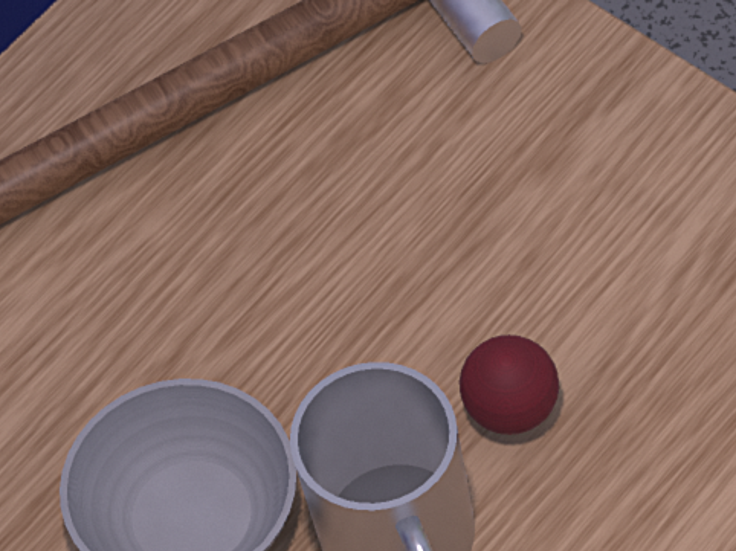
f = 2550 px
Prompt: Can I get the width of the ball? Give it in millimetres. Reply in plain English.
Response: The ball: about 41 mm.

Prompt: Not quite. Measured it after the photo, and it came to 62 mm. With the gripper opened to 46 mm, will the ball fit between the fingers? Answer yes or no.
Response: No

